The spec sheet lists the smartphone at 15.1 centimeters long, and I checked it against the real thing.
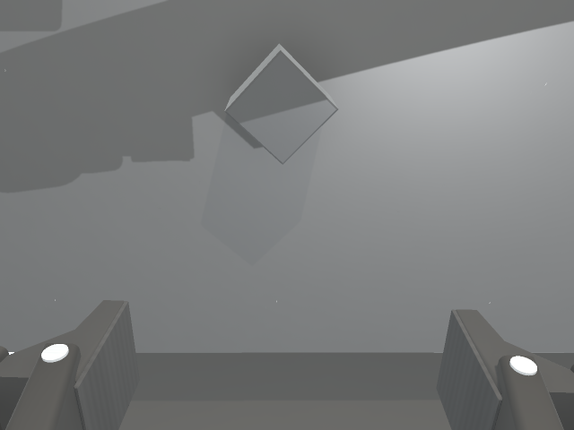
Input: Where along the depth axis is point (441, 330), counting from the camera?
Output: 43.8 centimeters.
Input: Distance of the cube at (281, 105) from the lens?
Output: 29.3 centimeters.
